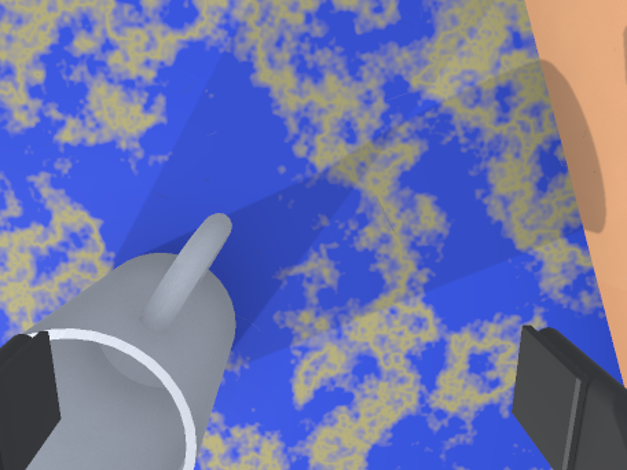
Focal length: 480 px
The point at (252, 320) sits 23.7cm from the camera.
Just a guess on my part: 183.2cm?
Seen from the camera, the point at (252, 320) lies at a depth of 23.7cm.
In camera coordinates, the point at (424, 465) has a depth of 25.5cm.
